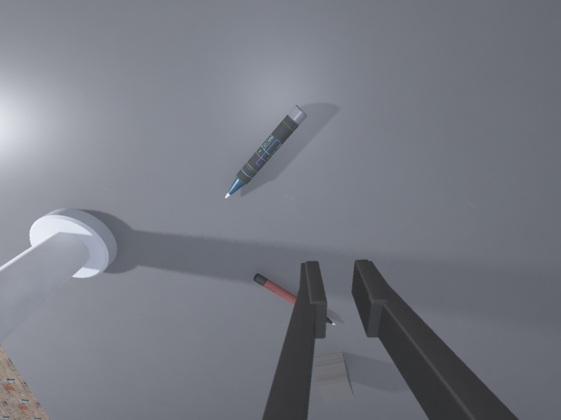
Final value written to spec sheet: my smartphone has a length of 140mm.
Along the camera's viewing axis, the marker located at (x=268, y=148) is 252mm out.
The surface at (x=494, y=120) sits 251mm from the camera.
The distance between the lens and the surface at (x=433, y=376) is 86mm.
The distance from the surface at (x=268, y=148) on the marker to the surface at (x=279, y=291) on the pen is 188mm.
